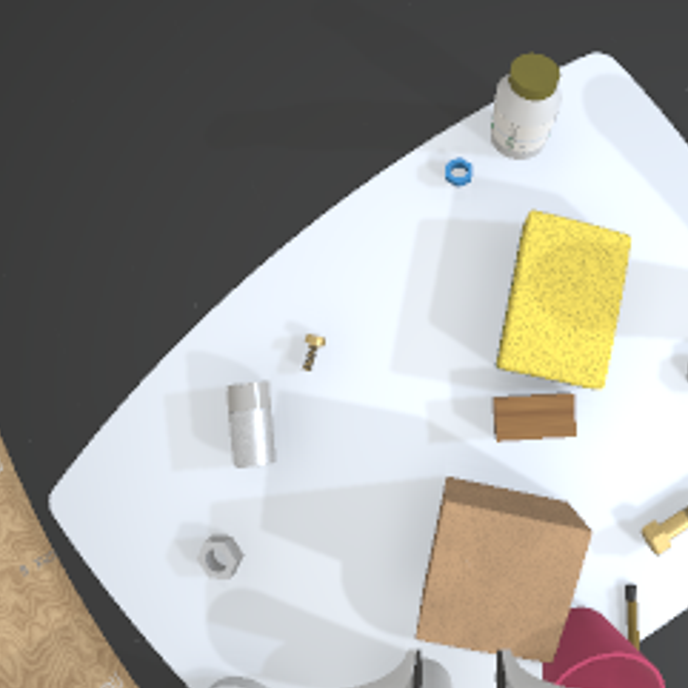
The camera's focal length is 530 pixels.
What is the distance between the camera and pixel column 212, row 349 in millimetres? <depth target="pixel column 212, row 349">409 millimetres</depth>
409 millimetres.
